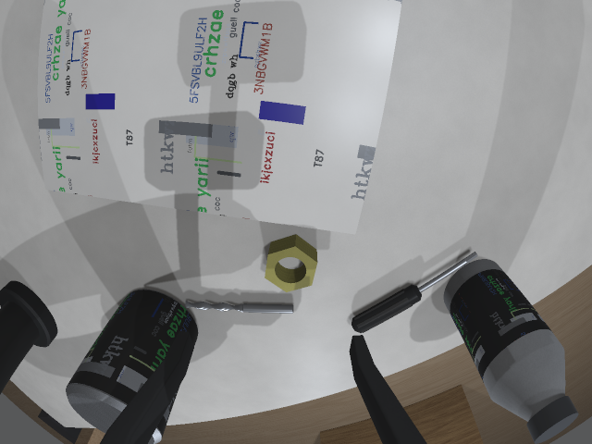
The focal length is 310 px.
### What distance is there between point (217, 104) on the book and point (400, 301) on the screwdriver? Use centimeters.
18

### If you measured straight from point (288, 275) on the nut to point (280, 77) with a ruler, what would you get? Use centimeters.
12.8

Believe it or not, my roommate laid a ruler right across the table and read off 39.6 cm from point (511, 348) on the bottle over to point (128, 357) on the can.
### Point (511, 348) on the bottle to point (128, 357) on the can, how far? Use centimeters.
39.6

